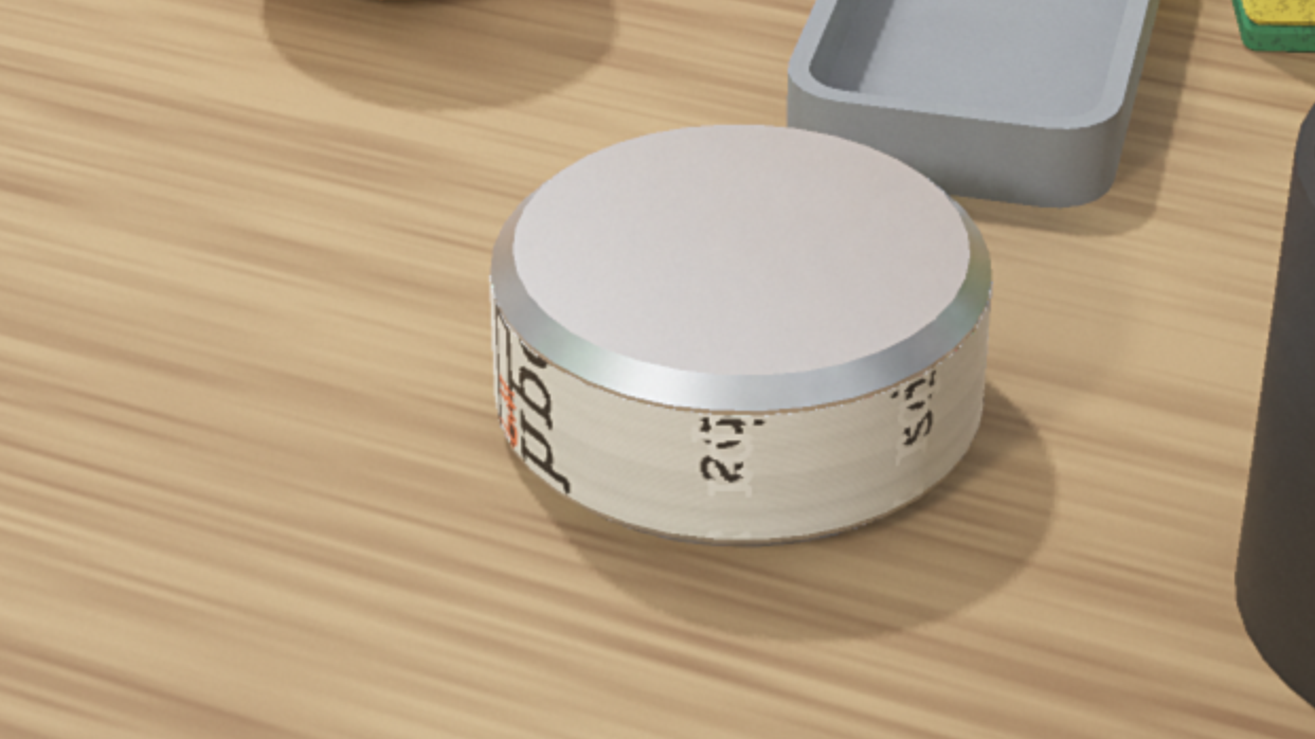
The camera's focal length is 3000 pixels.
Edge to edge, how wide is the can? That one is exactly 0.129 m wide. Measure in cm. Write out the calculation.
True size = 12.9 cm (as stated)
Answer: 12.9 cm
